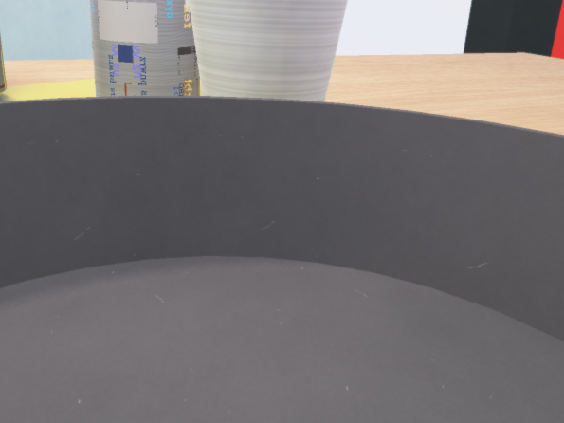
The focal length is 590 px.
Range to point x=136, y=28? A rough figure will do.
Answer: About 33 centimetres
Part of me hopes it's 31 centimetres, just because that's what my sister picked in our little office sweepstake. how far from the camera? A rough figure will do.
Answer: About 33 centimetres
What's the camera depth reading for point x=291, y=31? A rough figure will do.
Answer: About 24 centimetres
